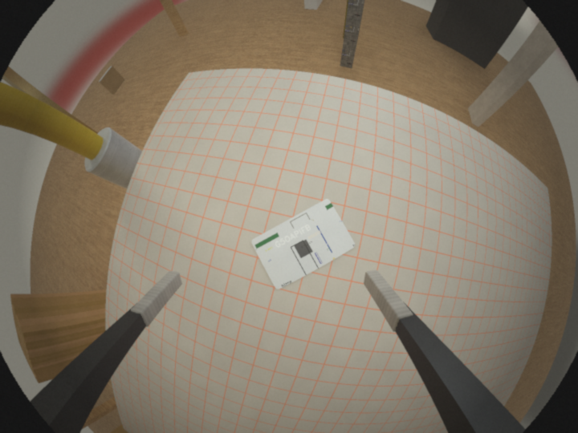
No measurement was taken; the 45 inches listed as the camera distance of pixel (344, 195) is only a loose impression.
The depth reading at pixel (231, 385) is 6.3 inches.
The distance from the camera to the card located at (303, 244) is 7.2 inches.
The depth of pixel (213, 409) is 6 inches.
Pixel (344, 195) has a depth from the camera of 7.5 inches.
